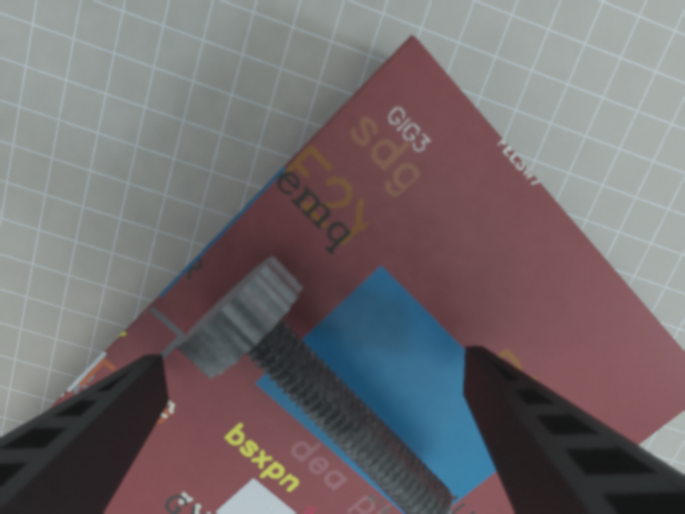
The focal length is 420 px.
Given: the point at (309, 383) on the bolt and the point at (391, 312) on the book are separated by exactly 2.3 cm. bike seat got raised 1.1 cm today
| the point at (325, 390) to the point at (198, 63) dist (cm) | 7.5 |
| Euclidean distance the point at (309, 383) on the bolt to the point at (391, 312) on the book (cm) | 2.3 |
